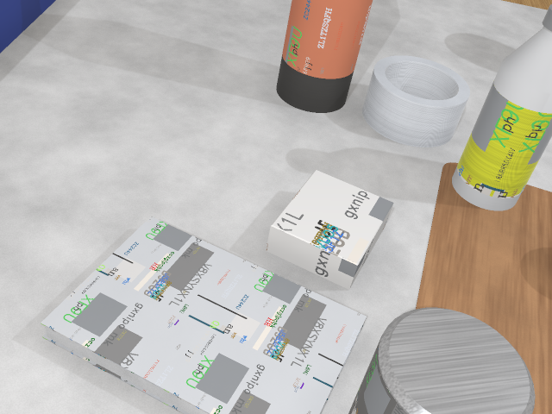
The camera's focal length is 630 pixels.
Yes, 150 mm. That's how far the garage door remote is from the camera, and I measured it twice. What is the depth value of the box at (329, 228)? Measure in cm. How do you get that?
Physical size: about 7.3 cm
Opposite edges: (286, 206), (373, 247)
Apparent size = sqrt((373 - 286)^2 + (247 - 206)^2) = 96 px
Depth = focal length * physical size / apparent size = 630 * 7.3 / 96 = 47.9 cm
